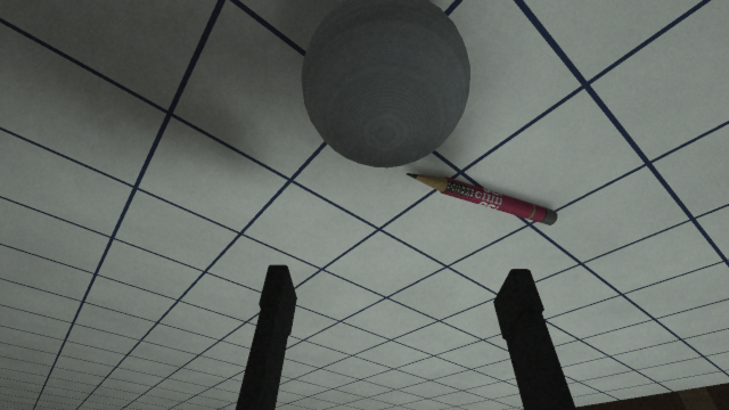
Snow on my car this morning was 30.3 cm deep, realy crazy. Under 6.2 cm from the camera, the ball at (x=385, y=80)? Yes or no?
no

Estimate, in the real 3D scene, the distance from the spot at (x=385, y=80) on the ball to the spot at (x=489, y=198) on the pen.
approx. 10.6 cm

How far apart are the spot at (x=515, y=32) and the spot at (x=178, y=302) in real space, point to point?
approx. 29.7 cm

